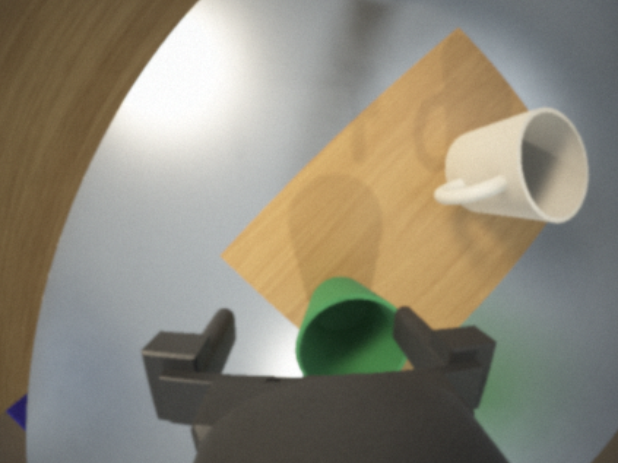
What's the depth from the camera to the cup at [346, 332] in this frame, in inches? The cup at [346, 332] has a depth from the camera of 10.1 in.
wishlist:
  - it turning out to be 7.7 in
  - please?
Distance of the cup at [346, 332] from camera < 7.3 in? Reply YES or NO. NO.
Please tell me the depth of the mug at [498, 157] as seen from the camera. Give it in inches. The mug at [498, 157] sits 6.6 in from the camera.
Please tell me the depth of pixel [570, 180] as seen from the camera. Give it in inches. The camera sees pixel [570, 180] at a depth of 6.6 in.
